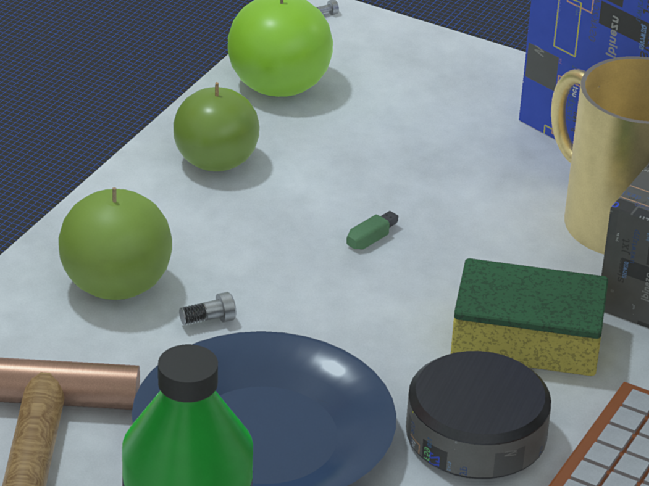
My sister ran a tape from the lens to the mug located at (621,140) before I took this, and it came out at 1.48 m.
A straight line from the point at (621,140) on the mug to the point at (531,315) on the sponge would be 0.14 m long.
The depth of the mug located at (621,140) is 1.48 m.
